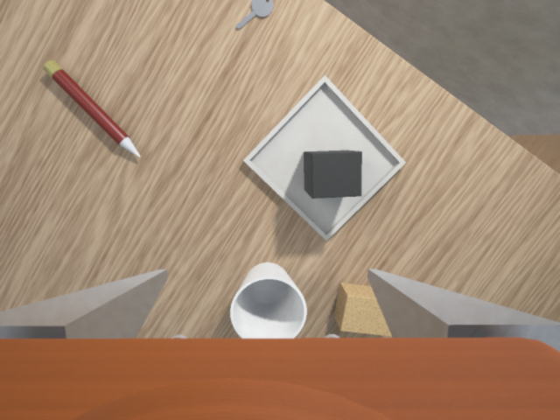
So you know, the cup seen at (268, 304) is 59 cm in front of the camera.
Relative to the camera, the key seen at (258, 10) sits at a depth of 51.1 cm.
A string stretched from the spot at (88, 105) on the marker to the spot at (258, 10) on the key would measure 27.7 cm.
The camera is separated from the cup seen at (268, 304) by 59 cm.
